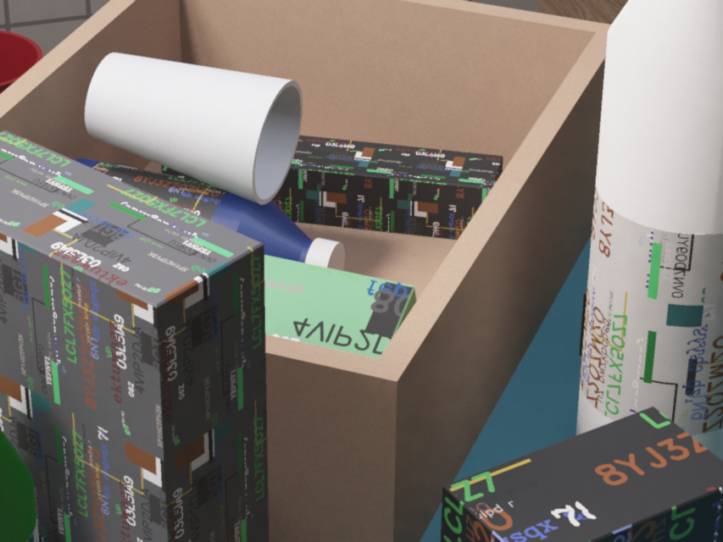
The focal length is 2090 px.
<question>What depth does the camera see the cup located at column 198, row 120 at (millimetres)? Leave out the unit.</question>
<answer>1131</answer>
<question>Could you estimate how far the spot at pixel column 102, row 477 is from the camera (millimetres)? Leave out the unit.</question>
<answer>842</answer>
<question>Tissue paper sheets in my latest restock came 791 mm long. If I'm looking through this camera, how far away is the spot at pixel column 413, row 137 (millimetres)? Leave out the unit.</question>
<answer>1320</answer>
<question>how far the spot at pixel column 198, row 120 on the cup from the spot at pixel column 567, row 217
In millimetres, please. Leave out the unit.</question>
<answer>222</answer>
